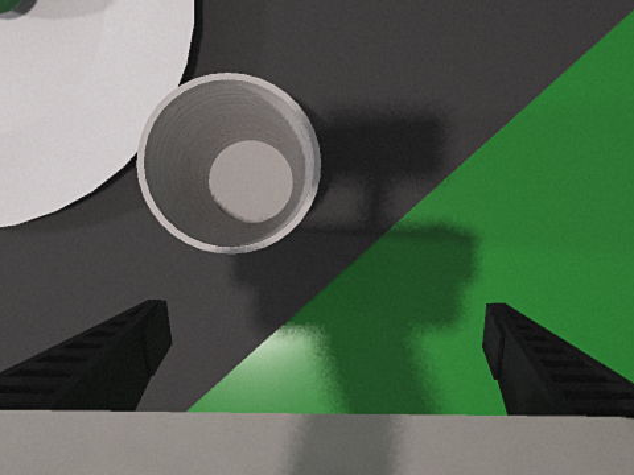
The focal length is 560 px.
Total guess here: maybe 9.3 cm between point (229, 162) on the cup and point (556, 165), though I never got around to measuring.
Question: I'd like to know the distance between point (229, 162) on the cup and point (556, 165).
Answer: 20.8 cm

